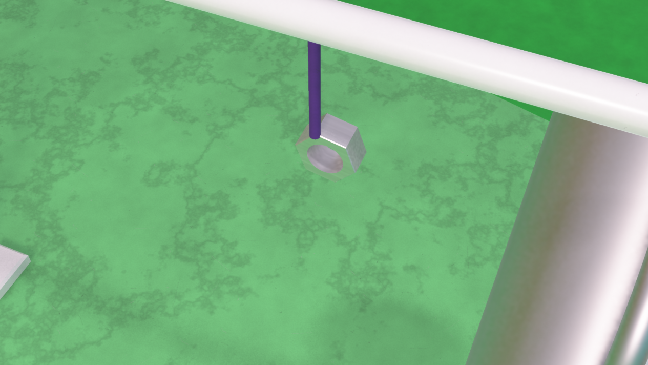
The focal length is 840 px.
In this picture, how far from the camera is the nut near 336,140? ~27 cm
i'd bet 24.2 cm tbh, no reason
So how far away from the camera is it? ~27 cm
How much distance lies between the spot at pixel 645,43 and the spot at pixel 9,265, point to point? ~150.5 cm
